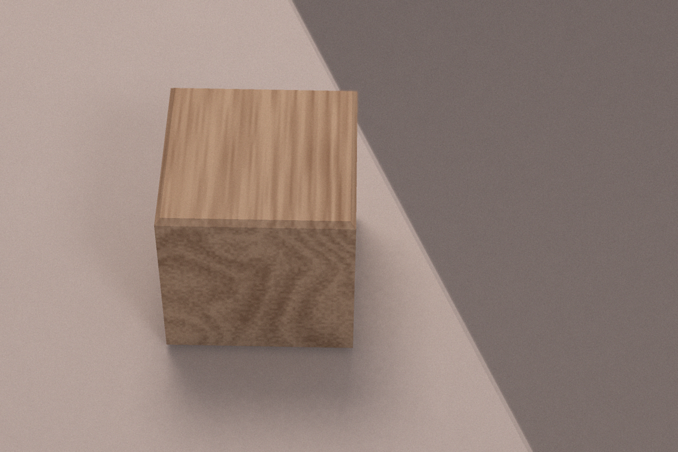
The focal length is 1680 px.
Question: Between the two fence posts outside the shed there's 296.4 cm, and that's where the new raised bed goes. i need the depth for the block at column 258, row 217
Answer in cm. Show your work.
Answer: Physical size: about 4.8 cm
Endpoints: (155, 215), (356, 219)
Apparent size = sqrt((356 - 155)^2 + (219 - 215)^2) = 201 px
Distance = focal length * physical size / apparent size = 1680 * 4.8 / 201 = 40.1 cm
